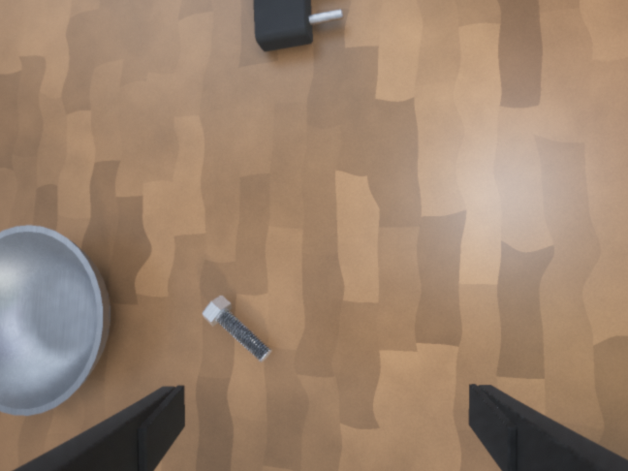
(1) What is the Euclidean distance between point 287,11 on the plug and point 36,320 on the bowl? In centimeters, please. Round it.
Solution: approximately 21 centimeters
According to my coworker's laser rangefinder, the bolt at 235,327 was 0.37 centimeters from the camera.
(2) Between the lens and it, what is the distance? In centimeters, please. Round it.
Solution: 0.37 centimeters can't be right. It looks like about 20 centimeters.
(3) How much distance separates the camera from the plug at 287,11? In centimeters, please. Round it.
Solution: approximately 20 centimeters
